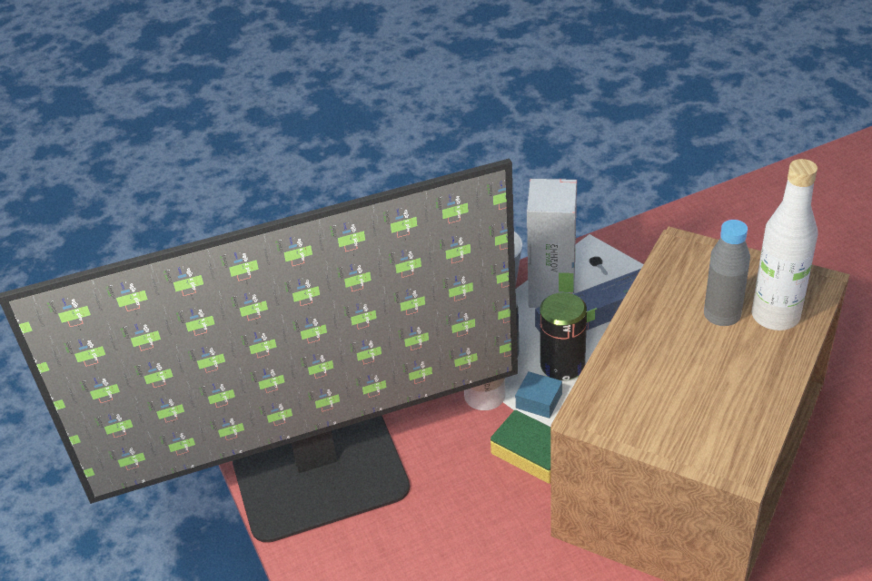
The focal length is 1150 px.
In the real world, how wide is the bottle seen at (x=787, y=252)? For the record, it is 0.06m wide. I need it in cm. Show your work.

Physical size = 6.0 cm (from the question)
Answer: 6.0 cm
